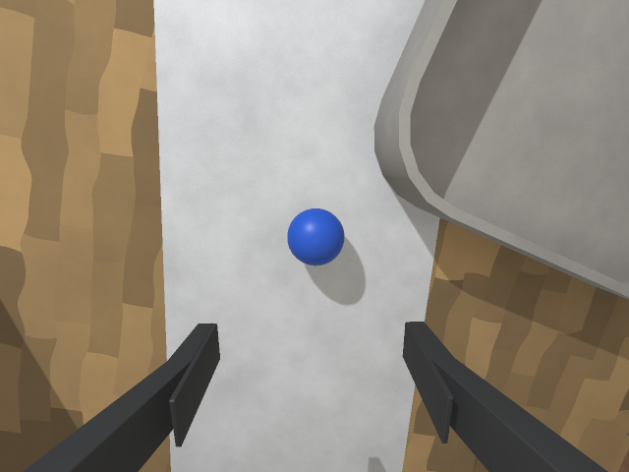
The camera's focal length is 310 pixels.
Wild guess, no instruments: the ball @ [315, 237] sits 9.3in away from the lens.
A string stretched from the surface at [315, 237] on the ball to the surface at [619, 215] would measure 10.4in.
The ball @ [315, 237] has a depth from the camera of 8.3in.
